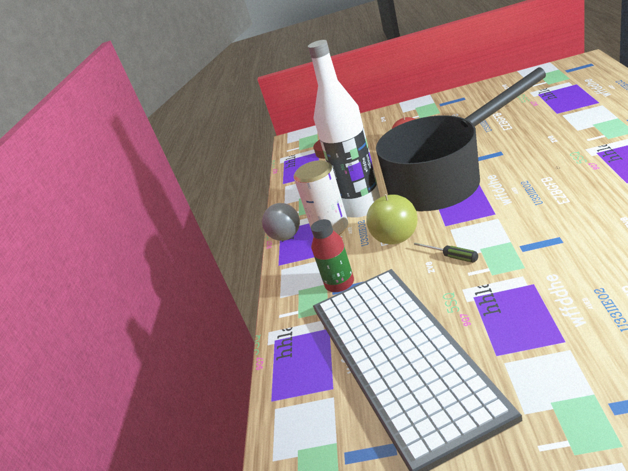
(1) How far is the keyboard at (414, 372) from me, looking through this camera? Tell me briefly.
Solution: Roughly 652 mm.
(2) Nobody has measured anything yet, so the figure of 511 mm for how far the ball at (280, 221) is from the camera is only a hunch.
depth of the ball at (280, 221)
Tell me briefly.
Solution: It's about 944 mm away.
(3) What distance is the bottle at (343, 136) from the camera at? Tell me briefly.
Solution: 895 mm.
